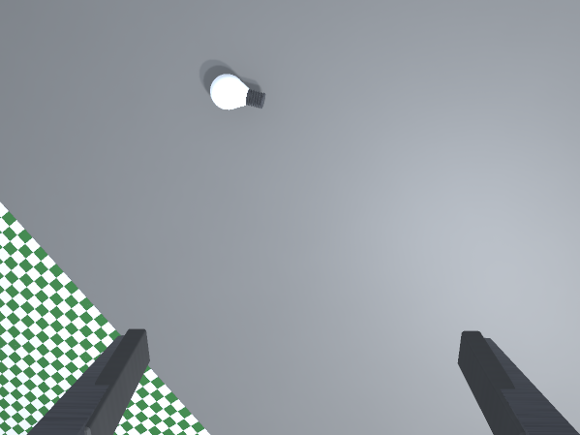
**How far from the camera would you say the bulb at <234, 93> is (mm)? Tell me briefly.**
384 millimeters, roughly.

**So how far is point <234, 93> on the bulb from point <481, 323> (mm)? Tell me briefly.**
About 311 millimeters apart.

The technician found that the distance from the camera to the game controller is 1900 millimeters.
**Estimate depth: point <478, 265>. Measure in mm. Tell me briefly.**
Roughly 432 millimeters from the viewpoint.

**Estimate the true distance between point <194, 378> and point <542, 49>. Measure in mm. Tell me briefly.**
Just about 446 millimeters.

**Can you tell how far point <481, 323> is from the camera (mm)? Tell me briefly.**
That's 448 millimeters.

